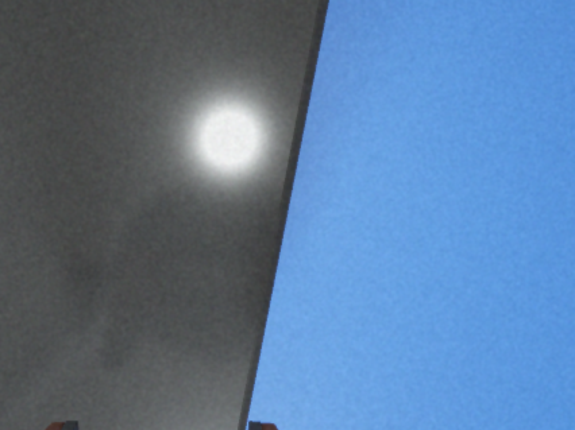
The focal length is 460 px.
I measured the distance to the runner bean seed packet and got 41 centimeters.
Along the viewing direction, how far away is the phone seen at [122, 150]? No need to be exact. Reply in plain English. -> Looks like 8 centimeters.
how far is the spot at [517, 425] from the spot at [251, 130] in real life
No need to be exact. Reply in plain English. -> About 9 centimeters apart.
